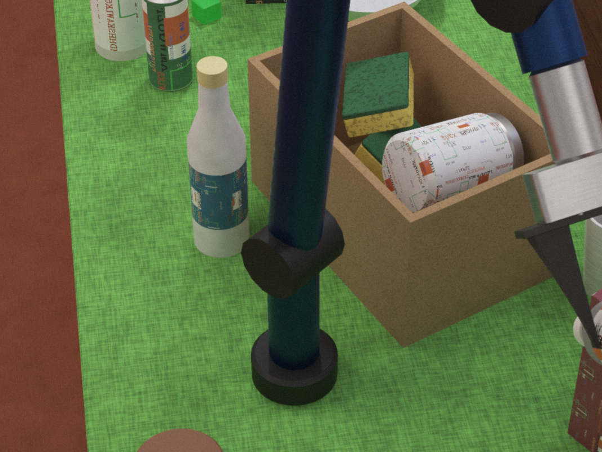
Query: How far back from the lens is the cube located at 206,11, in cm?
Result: 191.1
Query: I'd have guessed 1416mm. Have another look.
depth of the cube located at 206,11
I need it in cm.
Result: 191.1
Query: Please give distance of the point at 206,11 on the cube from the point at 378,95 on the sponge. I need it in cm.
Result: 41.8
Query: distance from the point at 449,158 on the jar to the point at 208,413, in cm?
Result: 33.9
